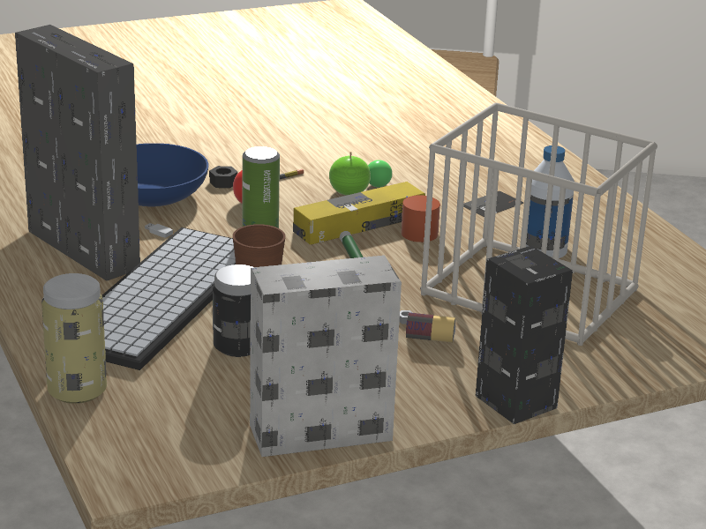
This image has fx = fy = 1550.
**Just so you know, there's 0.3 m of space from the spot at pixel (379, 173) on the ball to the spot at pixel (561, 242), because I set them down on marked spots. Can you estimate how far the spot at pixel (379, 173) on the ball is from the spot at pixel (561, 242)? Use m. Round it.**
0.3

